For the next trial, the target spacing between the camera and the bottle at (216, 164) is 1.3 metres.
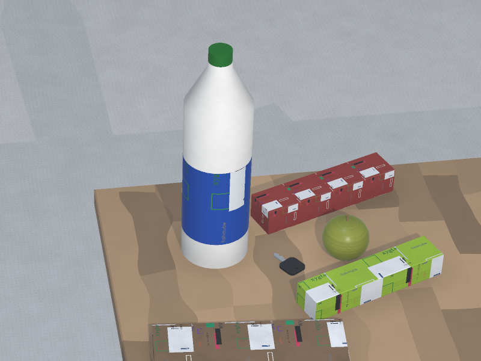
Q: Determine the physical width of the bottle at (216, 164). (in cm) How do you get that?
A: Depth ≈ 216.5 cm
Edge pixels: (183, 155), (251, 156)
Span in the image = √((251 - 183)² + (156 - 155)²) = 68 px
Focal length ≈ 1720 px
True span = depth × span in the image / focal length = 216.5 × 68 / 1720 = 8.6 cm
